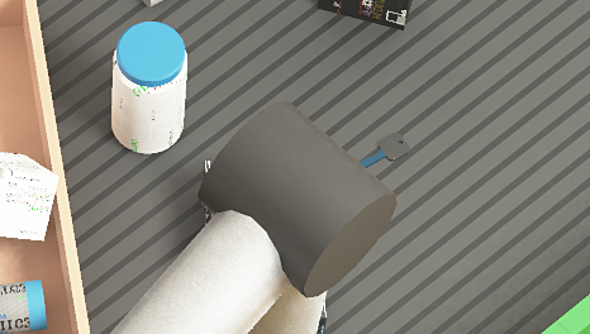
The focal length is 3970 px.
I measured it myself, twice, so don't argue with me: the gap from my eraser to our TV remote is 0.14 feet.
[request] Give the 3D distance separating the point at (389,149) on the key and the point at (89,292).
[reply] 1 foot.
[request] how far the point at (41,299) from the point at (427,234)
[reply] 1.2 feet.
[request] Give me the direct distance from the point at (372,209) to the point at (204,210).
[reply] 2.5 feet.
